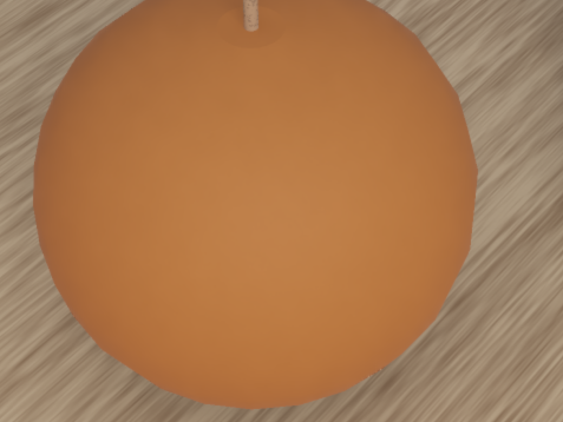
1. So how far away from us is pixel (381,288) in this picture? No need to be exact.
The camera sees pixel (381,288) at a depth of 26 centimeters.
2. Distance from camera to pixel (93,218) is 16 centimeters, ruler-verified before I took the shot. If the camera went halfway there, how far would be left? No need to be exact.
That comes to 8 centimeters.
